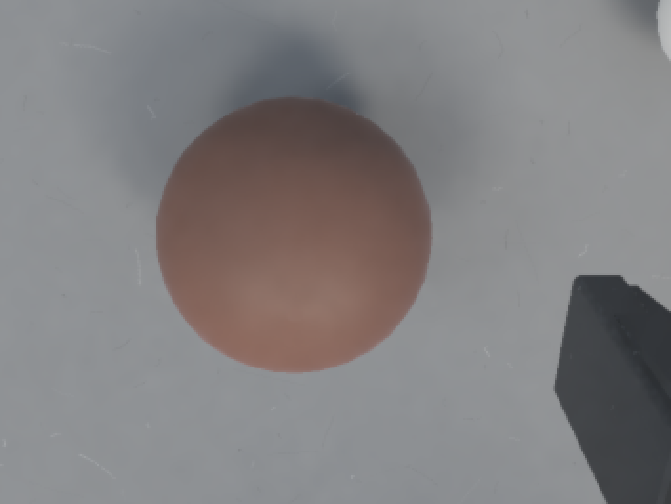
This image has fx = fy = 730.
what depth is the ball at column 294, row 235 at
146 mm

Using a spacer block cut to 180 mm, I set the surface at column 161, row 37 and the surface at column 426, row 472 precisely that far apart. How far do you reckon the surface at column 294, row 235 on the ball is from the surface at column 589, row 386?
67 mm

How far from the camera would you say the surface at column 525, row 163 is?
212 mm

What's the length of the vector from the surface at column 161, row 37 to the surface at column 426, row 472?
180 mm

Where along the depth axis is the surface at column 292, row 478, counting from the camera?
273 mm

